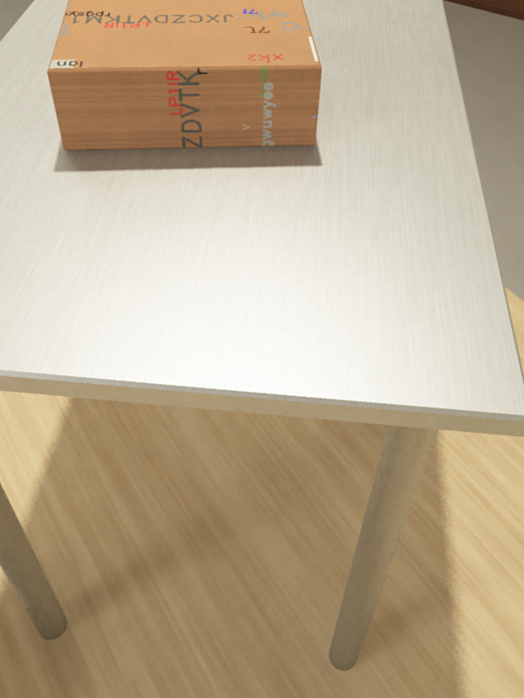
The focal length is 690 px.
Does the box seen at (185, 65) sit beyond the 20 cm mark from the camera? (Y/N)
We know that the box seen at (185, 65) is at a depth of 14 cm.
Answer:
N
